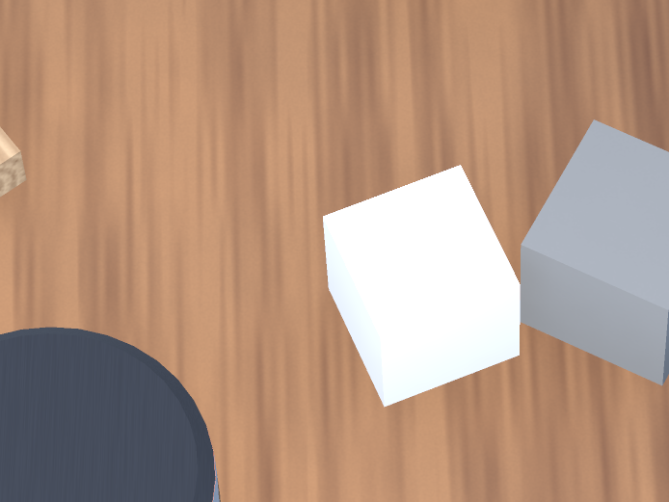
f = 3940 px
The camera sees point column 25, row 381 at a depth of 38.6 inches.
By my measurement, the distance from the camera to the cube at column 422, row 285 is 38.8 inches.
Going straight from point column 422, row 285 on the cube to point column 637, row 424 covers 2.7 inches.
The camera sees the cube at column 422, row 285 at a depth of 38.8 inches.
